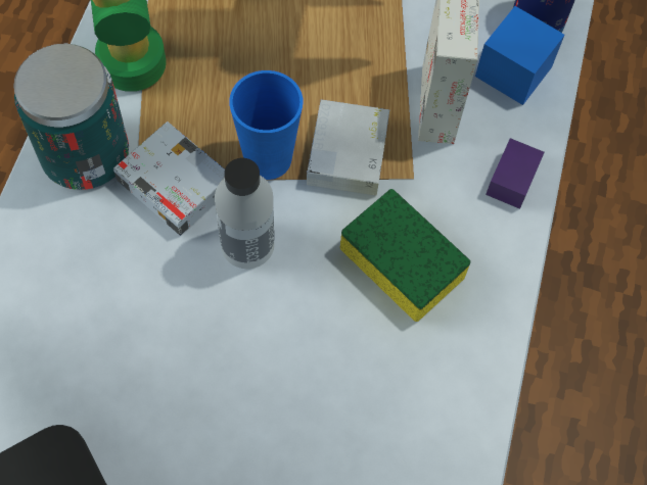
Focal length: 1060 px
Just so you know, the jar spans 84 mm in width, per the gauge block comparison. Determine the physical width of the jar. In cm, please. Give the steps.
Actual span = 8.4 cm (given)
No estimate is needed, so the answer is 8.4 cm.
